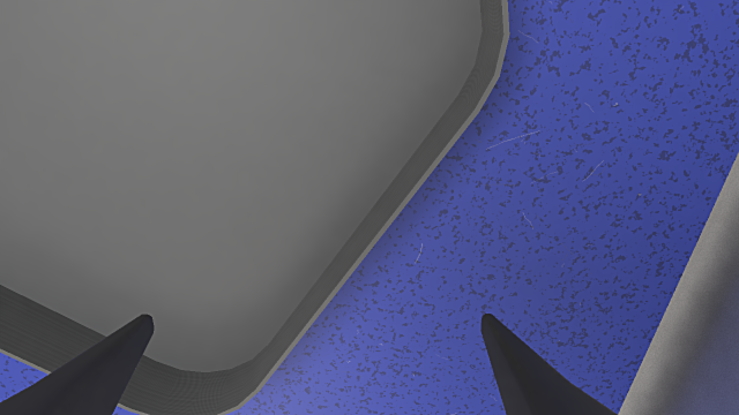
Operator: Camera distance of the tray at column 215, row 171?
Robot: 0.272 metres.
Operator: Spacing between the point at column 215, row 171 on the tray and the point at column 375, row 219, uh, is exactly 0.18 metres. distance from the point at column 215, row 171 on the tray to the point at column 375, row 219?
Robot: 0.18 metres.
